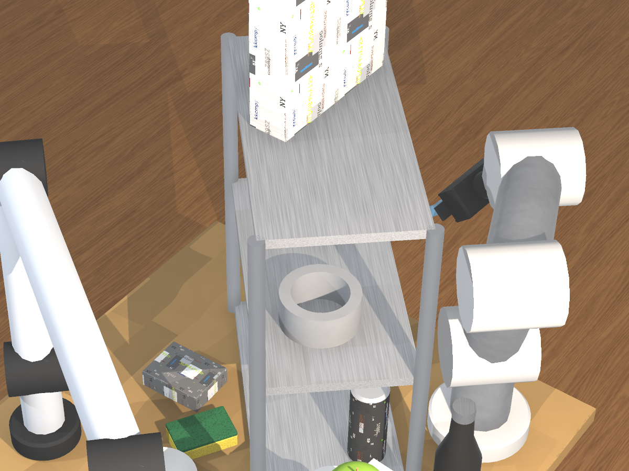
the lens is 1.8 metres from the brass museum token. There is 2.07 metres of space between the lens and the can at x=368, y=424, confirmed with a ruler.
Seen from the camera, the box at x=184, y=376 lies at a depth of 2.23 metres.
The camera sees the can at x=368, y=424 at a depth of 2.07 metres.
